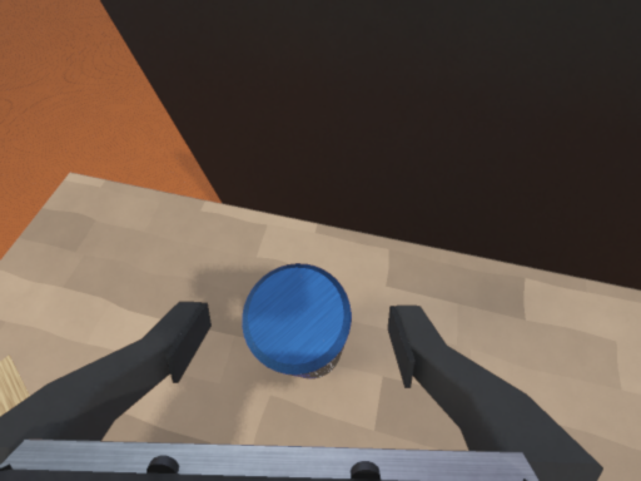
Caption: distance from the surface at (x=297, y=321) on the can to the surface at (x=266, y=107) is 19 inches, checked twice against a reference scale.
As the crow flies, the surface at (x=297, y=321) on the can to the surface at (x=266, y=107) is 19 inches.
